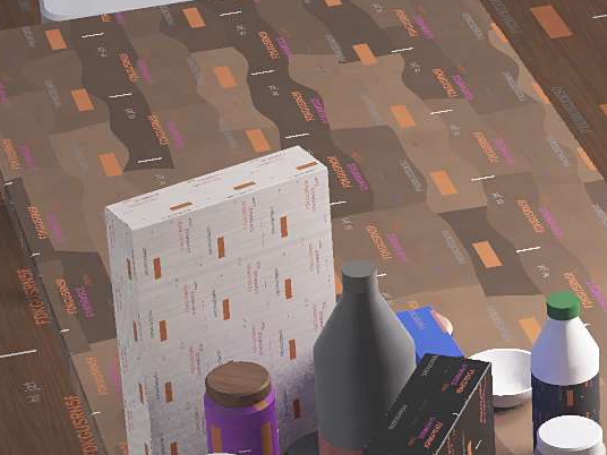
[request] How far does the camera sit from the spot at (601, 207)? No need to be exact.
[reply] About 3.8 meters
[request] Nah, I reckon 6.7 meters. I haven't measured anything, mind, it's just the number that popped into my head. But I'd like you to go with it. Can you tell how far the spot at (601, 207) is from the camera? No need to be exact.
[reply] About 3.8 meters
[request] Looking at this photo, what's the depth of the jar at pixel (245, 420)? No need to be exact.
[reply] About 3.2 meters
